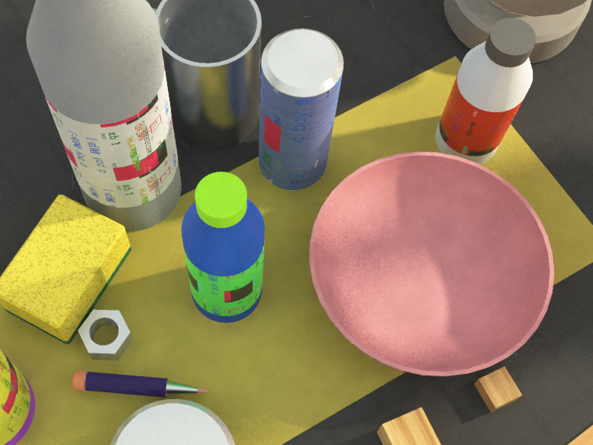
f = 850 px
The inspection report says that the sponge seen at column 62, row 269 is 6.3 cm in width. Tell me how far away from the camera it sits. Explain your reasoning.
True span ≈ 6.3 cm (given)
Edges: (24, 242), (102, 293)
Span in pixels = √((102 - 24)² + (293 - 242)²) = 93 px
Depth = focal length · true span / span in pixels = 850 · 6.3 / 93 = 57.6 cm
